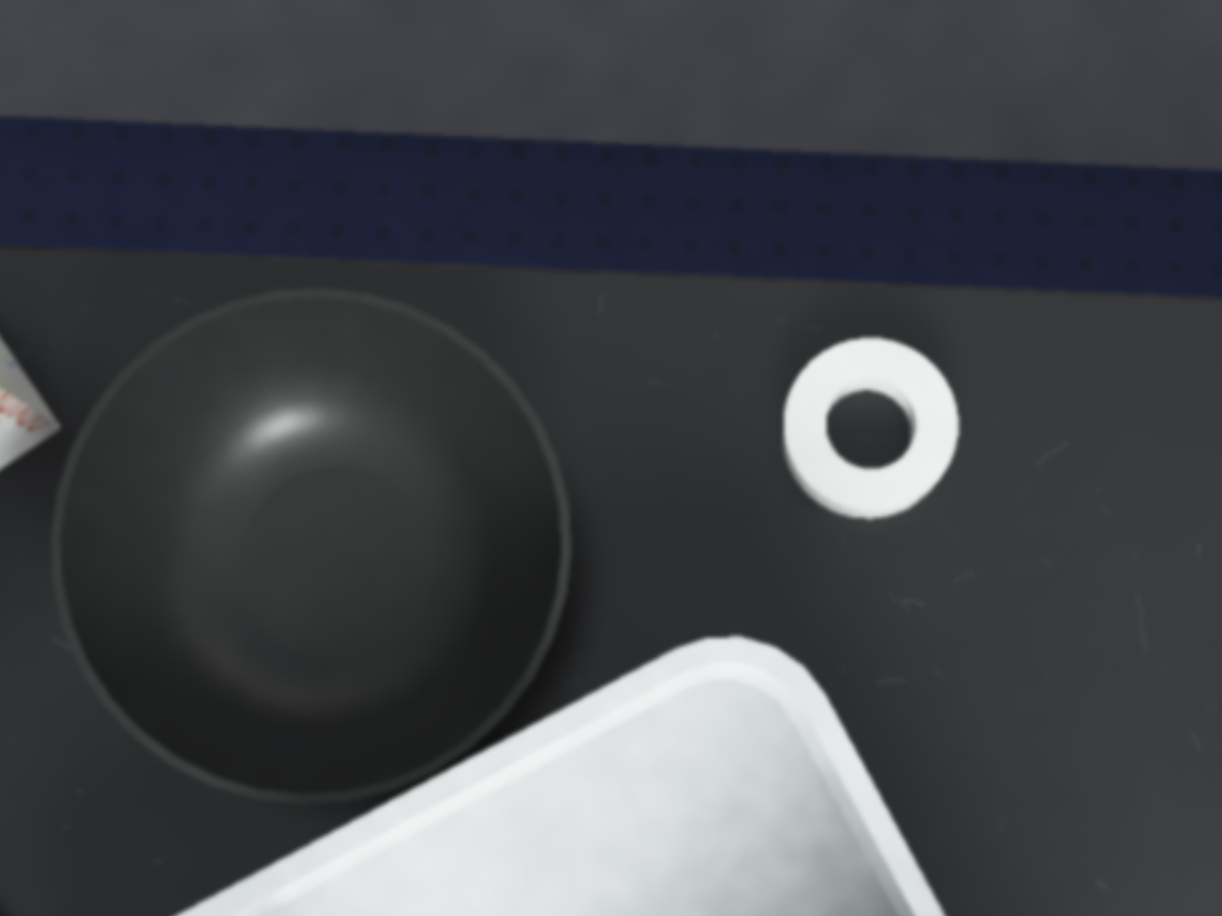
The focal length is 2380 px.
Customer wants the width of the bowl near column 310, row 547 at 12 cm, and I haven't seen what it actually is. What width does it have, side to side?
16.9 cm

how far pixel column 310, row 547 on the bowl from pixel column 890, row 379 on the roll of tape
21 cm

